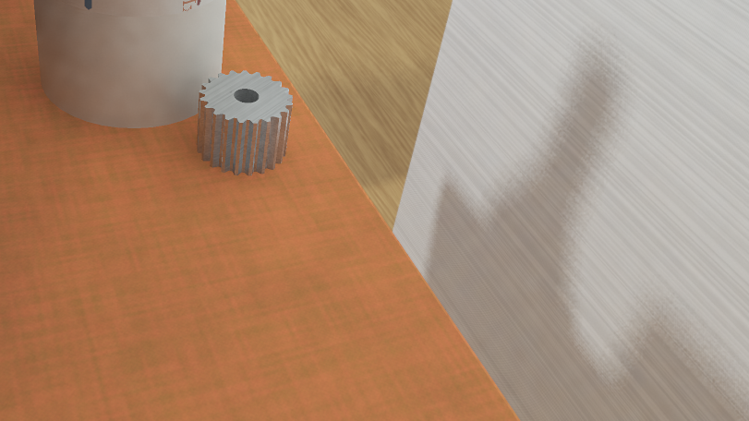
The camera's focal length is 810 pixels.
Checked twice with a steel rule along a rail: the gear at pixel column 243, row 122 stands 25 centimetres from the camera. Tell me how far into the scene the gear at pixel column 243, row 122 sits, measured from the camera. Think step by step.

Distance ≈ 25.0 cm (your figure)
There's nothing to calculate: the depth is 25.0 cm.
